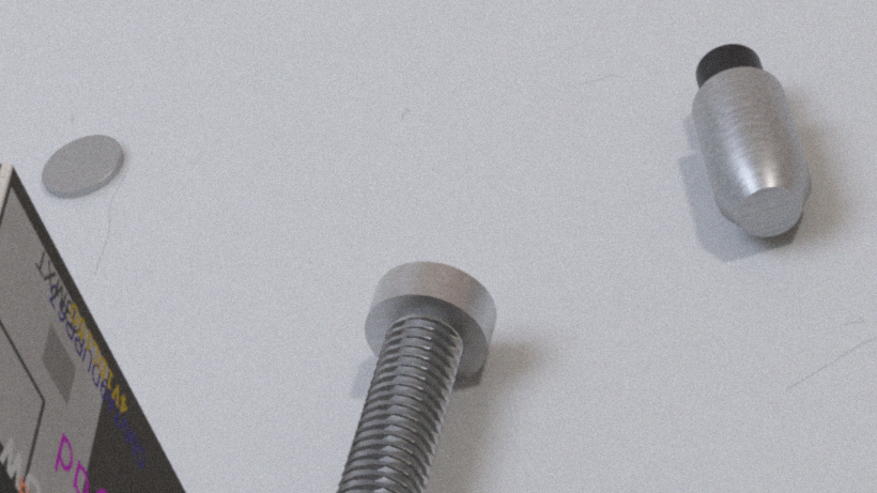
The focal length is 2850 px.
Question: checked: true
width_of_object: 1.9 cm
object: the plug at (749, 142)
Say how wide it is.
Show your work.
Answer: Physical size ≈ 1.9 cm (given)
There's nothing to calculate: the width is 1.9 cm.
